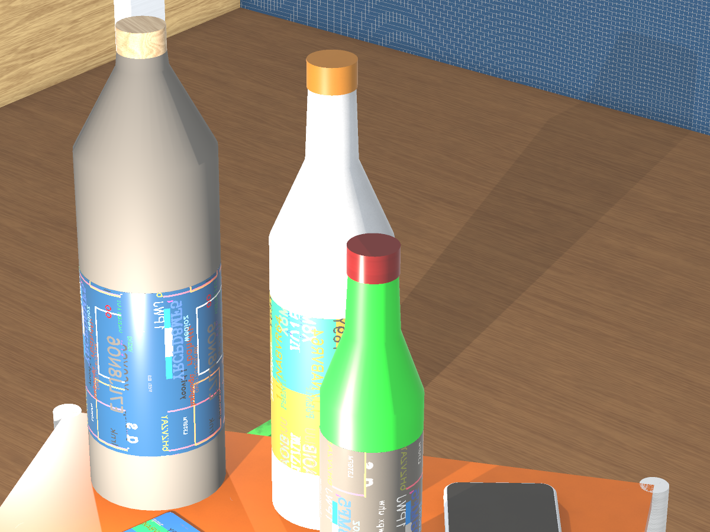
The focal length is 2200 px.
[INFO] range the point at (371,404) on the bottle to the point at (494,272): 10.4 ft
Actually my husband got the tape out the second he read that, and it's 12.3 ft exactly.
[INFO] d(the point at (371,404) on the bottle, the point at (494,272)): 12.3 ft
